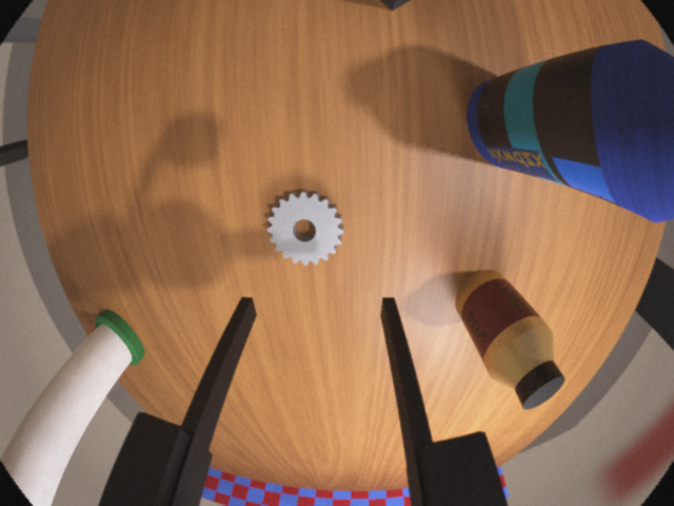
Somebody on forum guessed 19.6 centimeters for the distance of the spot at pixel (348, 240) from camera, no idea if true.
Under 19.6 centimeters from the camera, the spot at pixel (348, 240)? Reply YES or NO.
YES.

